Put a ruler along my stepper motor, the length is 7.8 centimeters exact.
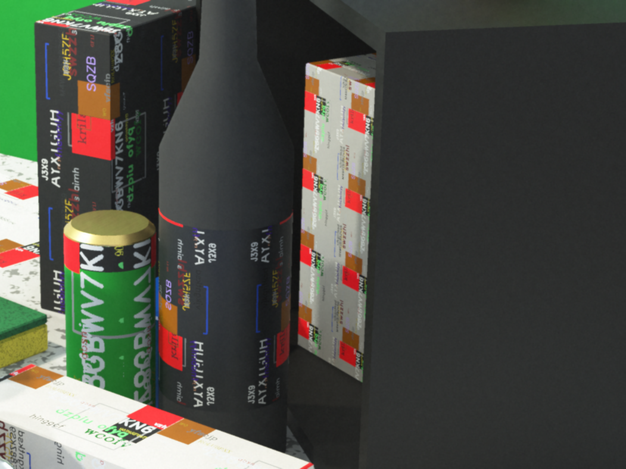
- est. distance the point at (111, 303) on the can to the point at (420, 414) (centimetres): 19.8
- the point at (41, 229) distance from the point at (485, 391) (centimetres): 41
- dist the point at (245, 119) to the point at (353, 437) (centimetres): 20.9
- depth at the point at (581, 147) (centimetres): 93
